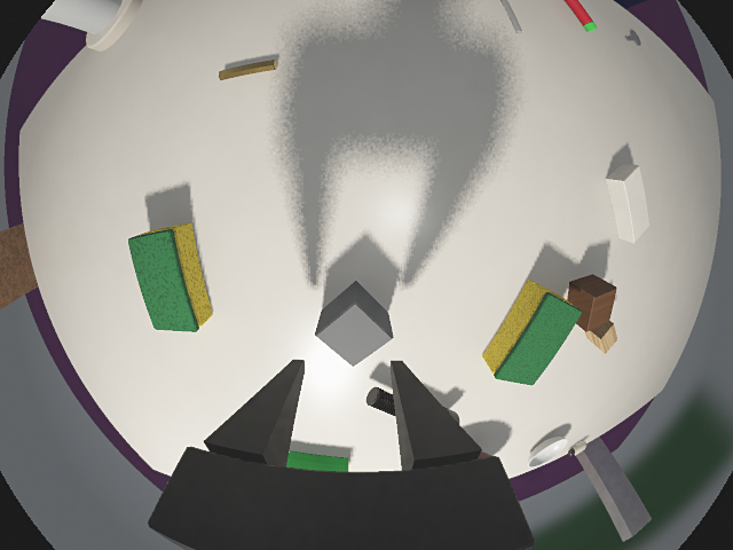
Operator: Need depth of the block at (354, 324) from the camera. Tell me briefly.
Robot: Depth: 17 cm.
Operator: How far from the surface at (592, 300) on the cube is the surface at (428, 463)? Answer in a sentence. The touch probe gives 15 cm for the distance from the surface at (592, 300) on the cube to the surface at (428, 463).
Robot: It's 15 cm.
